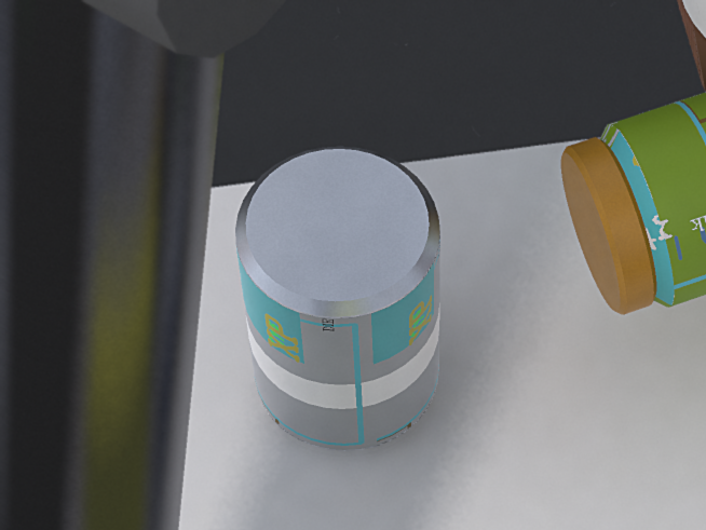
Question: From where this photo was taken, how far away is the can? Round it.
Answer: around 78 cm

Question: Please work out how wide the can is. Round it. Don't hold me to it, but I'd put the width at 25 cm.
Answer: around 7 cm

